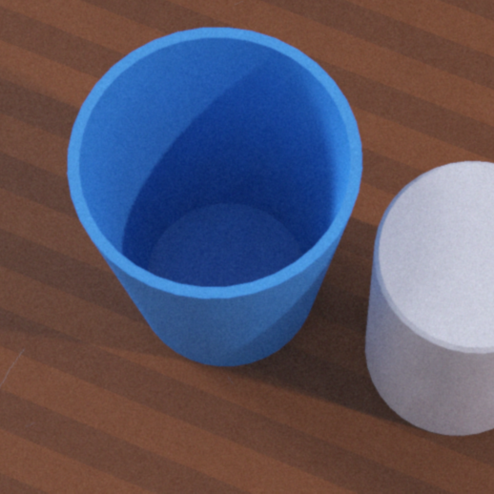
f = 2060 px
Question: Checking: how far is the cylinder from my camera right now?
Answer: roughly 54 cm

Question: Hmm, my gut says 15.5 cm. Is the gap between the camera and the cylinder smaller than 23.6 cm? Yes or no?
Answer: no

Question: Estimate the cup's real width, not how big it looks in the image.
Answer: roughly 7.6 cm

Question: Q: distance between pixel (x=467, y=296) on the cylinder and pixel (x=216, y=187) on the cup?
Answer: roughly 11.4 cm

